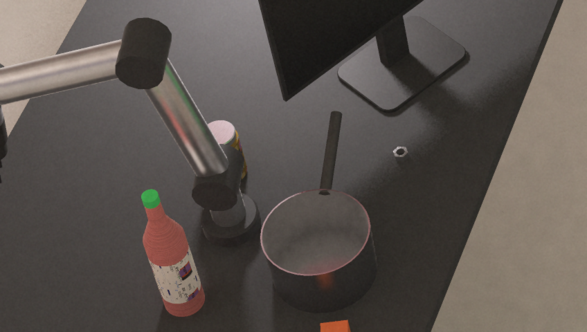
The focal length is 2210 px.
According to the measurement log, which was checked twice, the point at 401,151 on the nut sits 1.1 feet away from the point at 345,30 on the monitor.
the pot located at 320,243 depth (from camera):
17.8 feet
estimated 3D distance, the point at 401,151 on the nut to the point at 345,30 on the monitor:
1.1 feet
